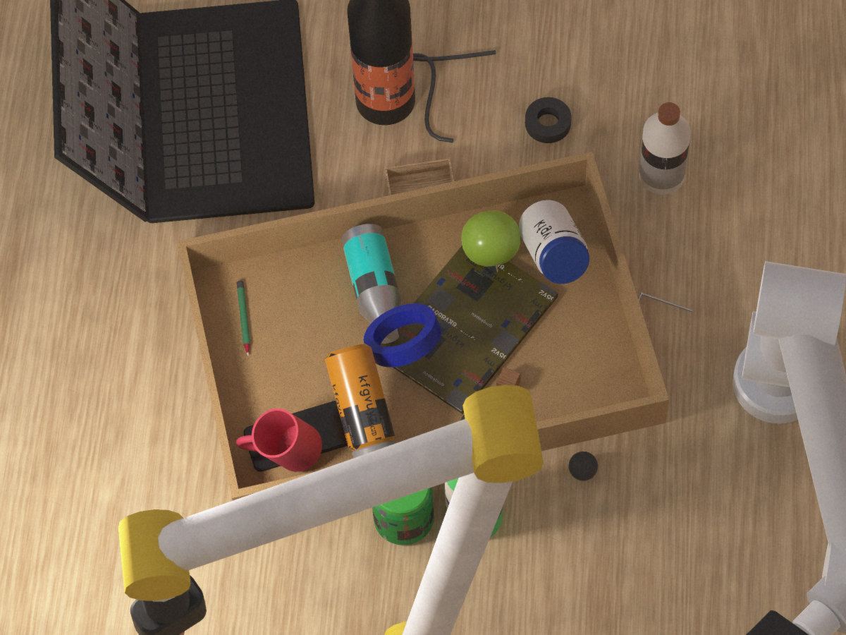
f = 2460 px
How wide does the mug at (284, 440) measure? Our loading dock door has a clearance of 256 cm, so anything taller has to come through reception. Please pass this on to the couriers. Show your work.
Distance from the camera ≈ 330.1 cm
Edge pixels: (254, 425), (319, 455)
Span in the image = √((319 - 254)² + (455 - 425)²) = 72 px
Actual span = distance from the camera × span in the image / focal length = 330.1 × 72 / 2460 = 9.7 cm
